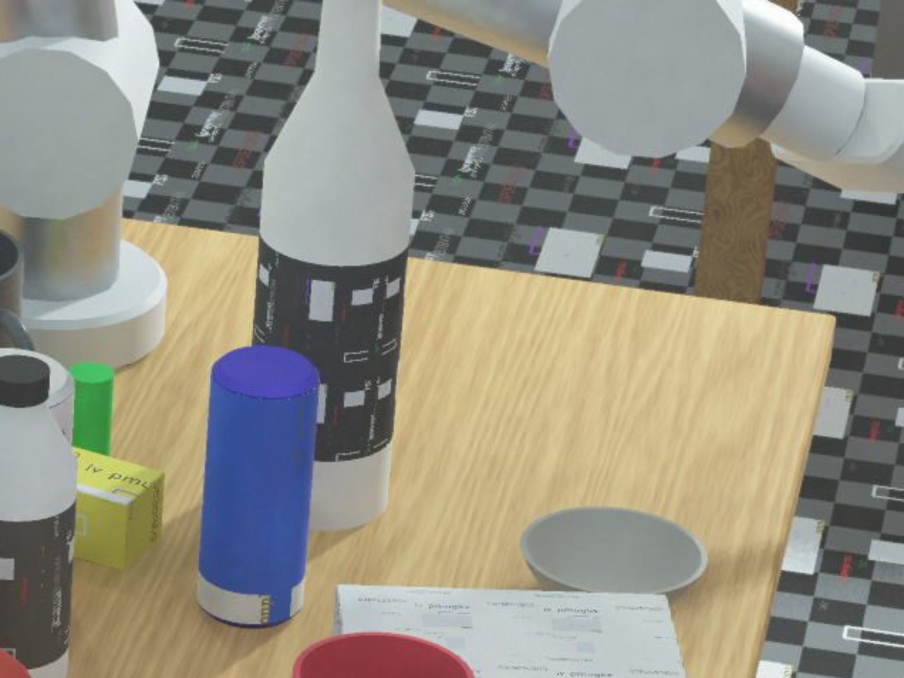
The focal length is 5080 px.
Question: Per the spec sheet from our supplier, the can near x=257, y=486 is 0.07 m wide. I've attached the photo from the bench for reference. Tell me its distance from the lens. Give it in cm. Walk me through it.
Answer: Actual size ≈ 7.0 cm, as given
Edges: (204, 483), (310, 490)
Apparent size = √((310 − 204)² + (490 − 483)²) = 106 px
Distance from the camera = focal length × actual size / apparent size = 5080 × 7.0 / 106 = 335.5 cm
